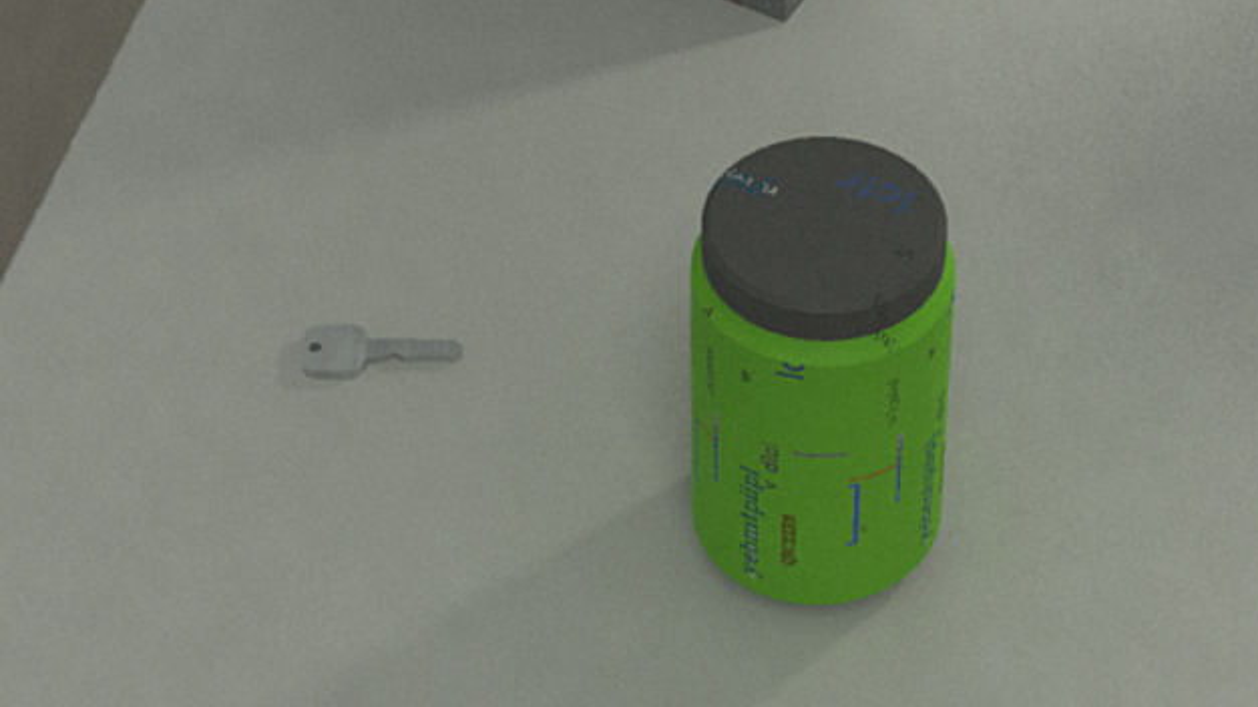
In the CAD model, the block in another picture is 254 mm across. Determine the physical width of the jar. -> 72 mm
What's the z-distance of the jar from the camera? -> 1101 mm
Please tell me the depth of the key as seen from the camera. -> 1238 mm
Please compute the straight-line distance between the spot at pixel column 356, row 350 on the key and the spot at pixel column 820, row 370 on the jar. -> 201 mm
